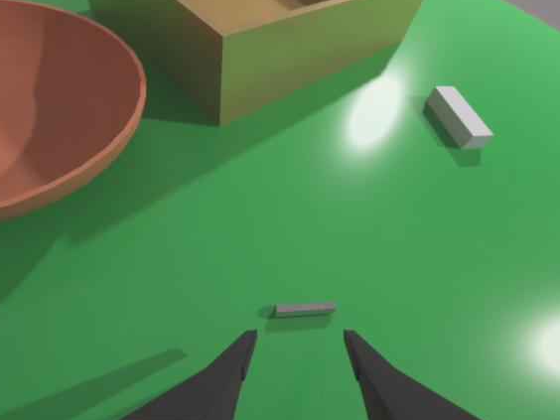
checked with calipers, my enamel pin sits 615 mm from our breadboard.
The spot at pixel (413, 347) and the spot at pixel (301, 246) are 89 mm apart.
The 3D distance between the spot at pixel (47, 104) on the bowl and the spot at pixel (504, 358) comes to 346 mm.
